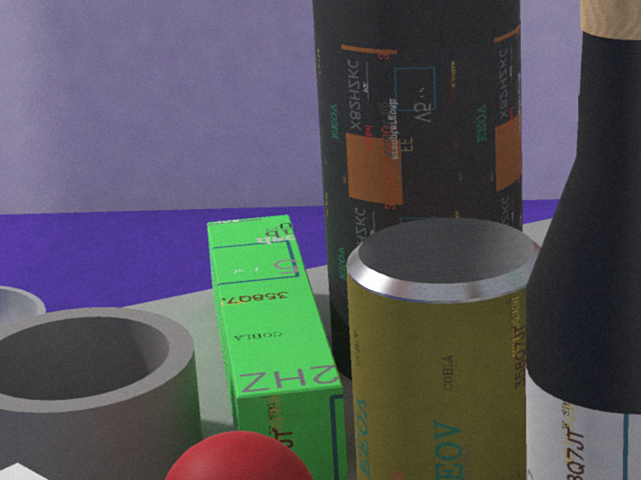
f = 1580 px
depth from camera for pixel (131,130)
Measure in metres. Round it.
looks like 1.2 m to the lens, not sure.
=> 3.55
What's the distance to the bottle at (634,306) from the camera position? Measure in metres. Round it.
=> 0.41
